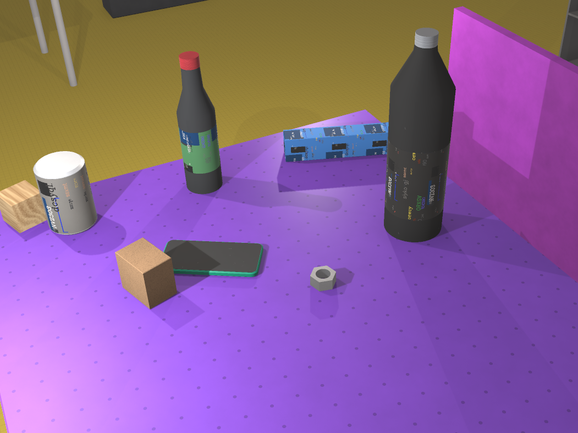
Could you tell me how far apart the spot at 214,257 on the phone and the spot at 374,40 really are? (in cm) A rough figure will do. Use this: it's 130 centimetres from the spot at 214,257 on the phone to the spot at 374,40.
130
